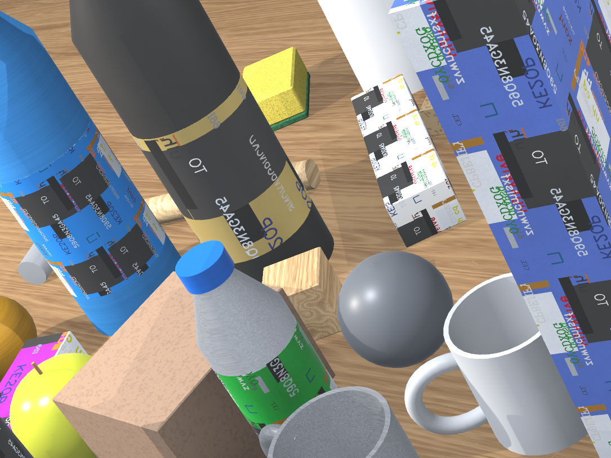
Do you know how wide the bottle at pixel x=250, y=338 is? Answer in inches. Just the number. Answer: 2.1
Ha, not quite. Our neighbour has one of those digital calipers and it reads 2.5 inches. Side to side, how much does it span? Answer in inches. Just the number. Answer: 2.5
